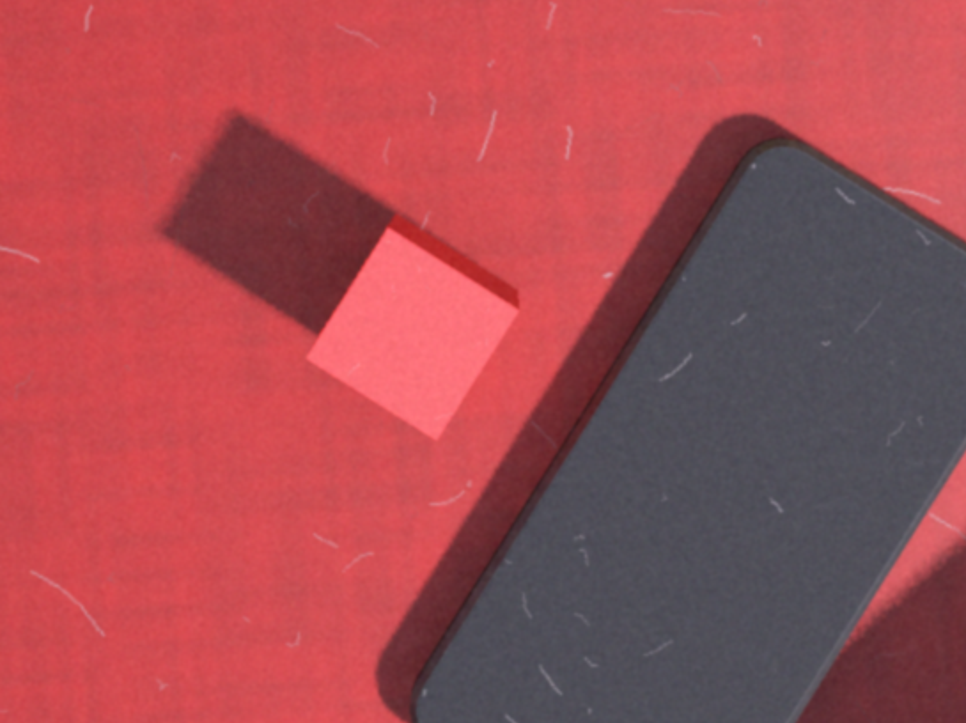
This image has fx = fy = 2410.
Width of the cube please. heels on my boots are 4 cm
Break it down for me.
Depth ≈ 45.7 cm
Edges: (351, 286), (480, 367)
Size in the image = √((480 − 351)² + (367 − 286)²) = 152 px
Real size = depth × size in the image ÷ focal length = 45.7 × 152 ÷ 2410 = 2.9 cm
